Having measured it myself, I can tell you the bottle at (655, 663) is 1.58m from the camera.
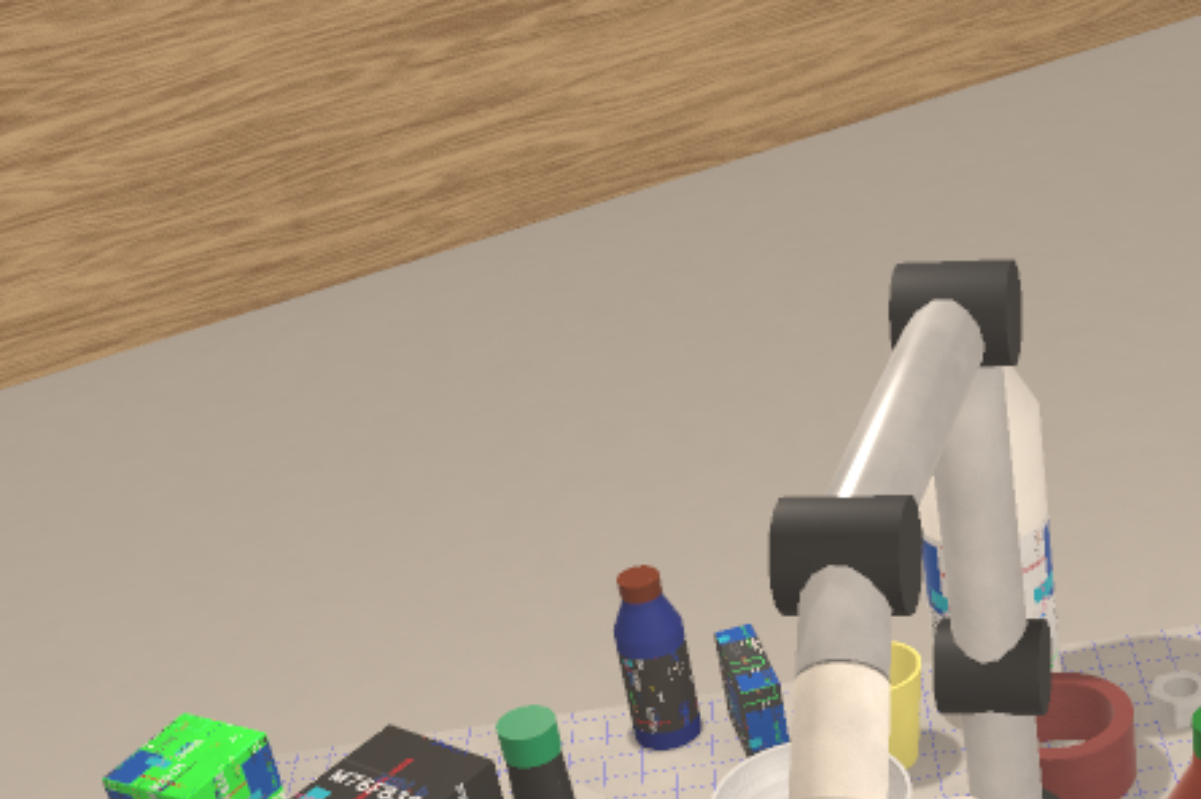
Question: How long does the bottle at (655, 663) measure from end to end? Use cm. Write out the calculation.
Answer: Depth ~ 158.0 cm (from the question)
Edges: (636, 566), (671, 748)
Size in pixels = sqrt((671 - 636)**2 + (748 - 566)**2) = 185 px
Focal length ~ 2230 px
Actual size = depth * size in pixels / focal length = 158.0 * 185 / 2230 = 13.1 cm
